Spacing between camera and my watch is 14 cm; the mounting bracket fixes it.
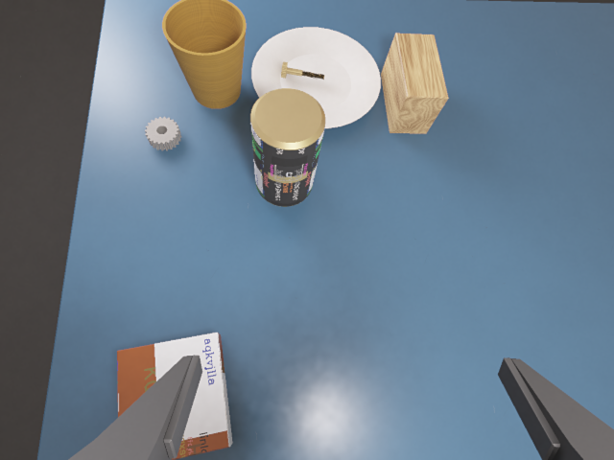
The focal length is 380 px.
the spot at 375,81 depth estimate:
49.2 cm
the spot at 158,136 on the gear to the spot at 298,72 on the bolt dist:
19.2 cm
